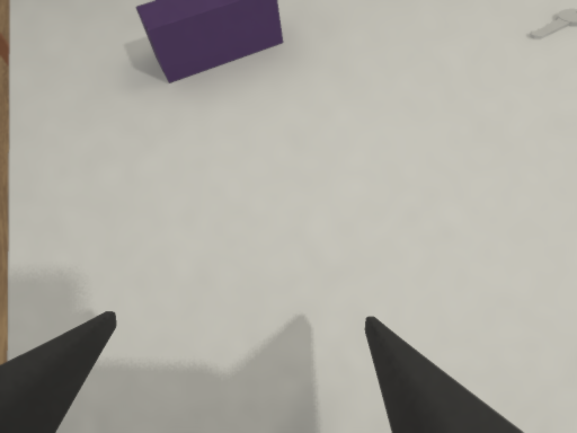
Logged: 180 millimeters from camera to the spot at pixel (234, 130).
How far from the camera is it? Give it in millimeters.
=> You said it's 180 millimeters.
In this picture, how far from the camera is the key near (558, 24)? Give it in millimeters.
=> Depth: 198 millimeters.
